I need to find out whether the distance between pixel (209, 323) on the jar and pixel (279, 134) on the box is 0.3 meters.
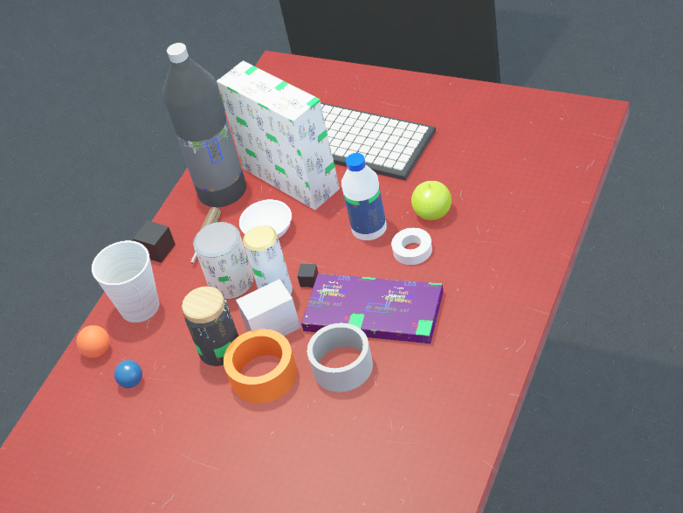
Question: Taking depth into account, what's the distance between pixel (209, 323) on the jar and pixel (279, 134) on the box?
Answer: About 0.4 meters apart.

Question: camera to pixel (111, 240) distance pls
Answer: Pixel (111, 240) sits about 3.3 meters away.

